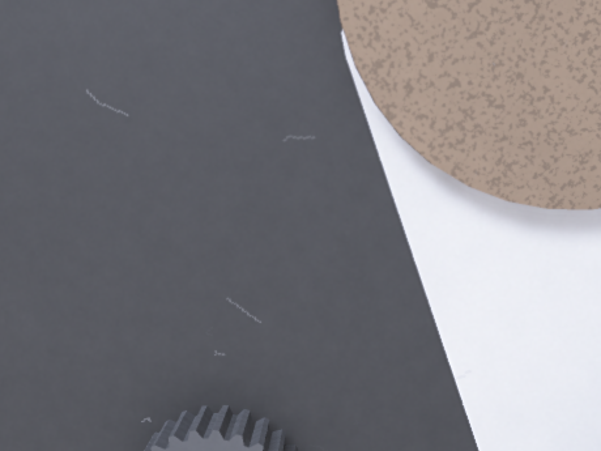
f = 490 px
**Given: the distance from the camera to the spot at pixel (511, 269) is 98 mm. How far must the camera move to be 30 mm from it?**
It works out to 68 mm.

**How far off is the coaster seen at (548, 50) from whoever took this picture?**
85 mm from the camera.

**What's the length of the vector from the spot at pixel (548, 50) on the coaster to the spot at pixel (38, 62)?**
I get 94 mm.

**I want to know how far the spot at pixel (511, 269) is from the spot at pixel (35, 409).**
Straight line: 110 mm.

